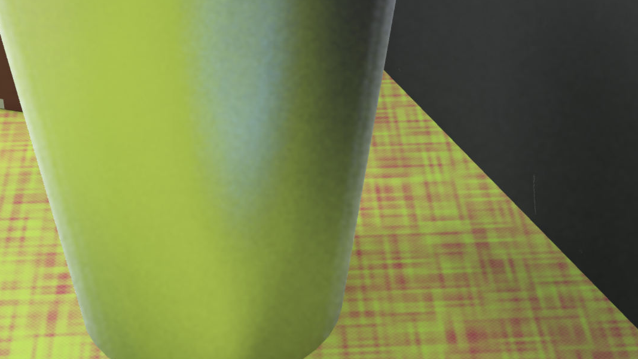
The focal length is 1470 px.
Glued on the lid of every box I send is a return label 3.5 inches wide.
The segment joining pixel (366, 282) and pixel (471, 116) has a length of 2.5 inches.
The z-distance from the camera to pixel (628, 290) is 13.5 inches.
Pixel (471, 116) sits 15.6 inches from the camera.
